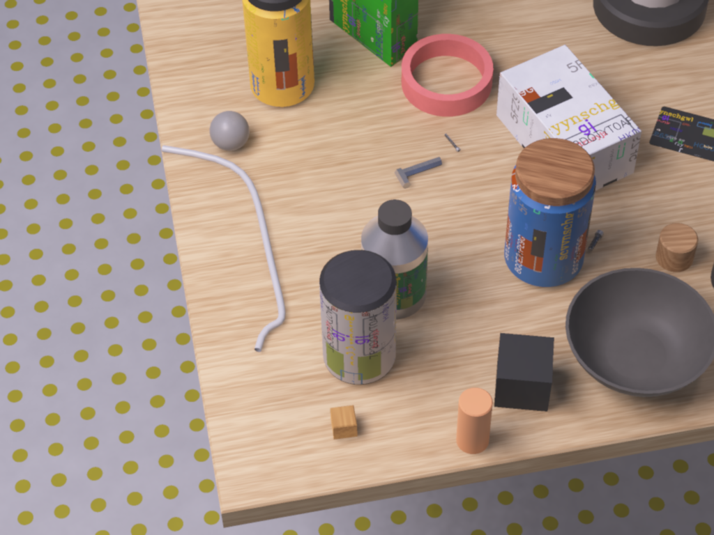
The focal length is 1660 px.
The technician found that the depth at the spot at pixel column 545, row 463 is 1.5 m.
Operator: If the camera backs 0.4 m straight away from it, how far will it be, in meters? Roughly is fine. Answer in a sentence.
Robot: That would be 1.9 m.
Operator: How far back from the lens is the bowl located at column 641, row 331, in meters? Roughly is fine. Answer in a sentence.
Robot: The camera depth at the bowl located at column 641, row 331 is 1.6 m.
